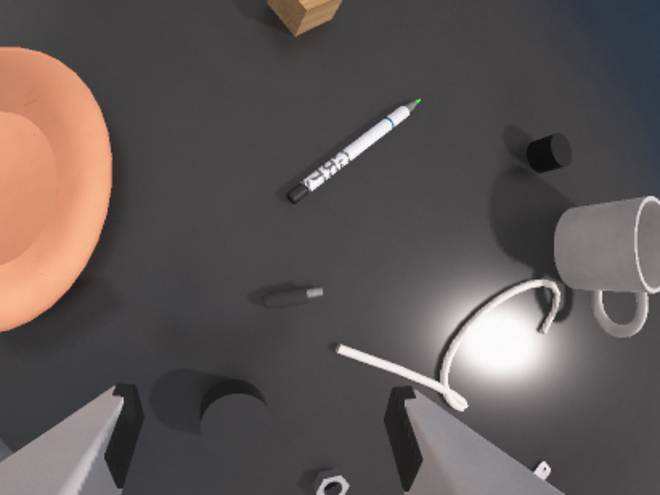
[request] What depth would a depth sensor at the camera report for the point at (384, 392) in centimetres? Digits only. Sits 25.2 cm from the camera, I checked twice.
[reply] 25.2
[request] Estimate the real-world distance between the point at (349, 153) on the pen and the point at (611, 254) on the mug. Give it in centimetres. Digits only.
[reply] 20
